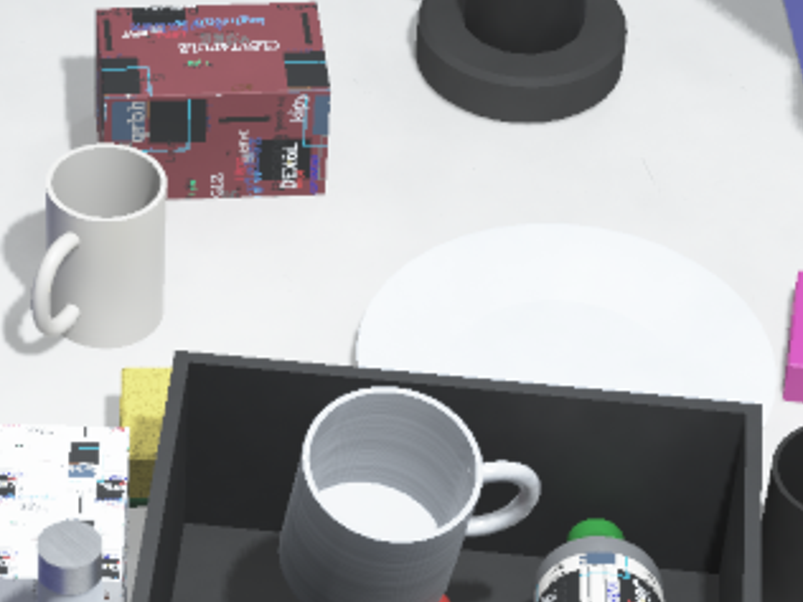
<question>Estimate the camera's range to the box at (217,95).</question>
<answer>217 cm</answer>
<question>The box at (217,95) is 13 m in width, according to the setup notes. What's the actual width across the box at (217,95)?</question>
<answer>That 13 m doesn't fit this picture. I'd estimate 13 cm.</answer>
